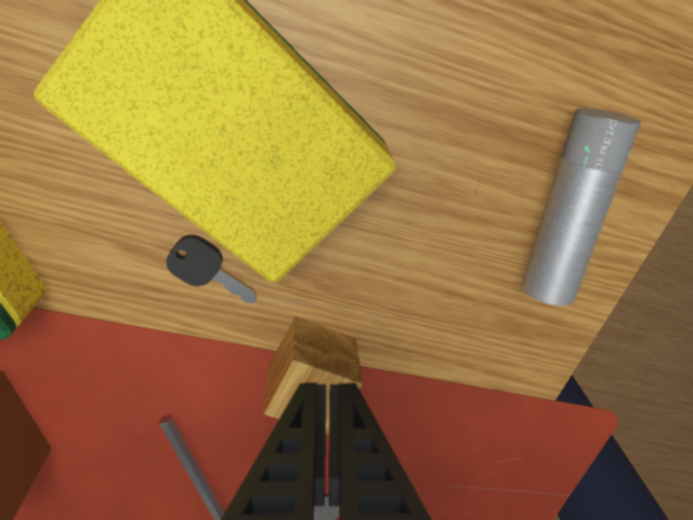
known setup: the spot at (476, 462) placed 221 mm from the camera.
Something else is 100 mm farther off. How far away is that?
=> 321 mm
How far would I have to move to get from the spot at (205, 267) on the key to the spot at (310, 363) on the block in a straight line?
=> 45 mm
